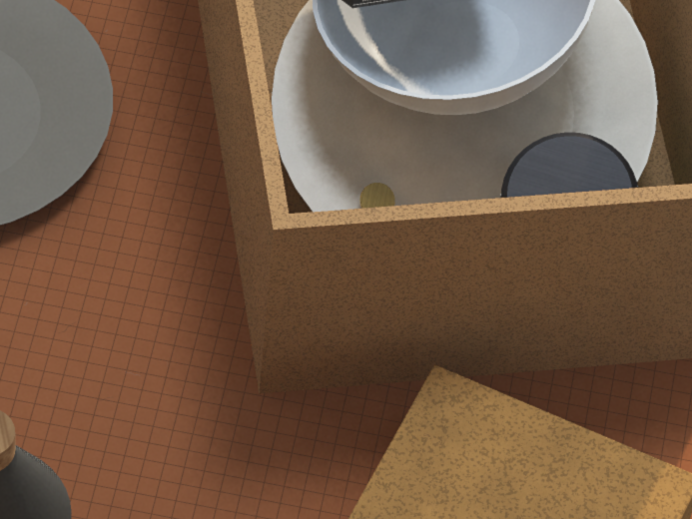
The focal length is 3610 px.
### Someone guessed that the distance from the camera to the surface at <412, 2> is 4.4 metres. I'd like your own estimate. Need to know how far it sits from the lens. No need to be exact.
roughly 2.3 metres

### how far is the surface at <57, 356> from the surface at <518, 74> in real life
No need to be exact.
roughly 0.3 metres

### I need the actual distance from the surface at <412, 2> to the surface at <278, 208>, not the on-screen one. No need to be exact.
roughly 0.3 metres

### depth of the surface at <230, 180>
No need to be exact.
roughly 2.3 metres

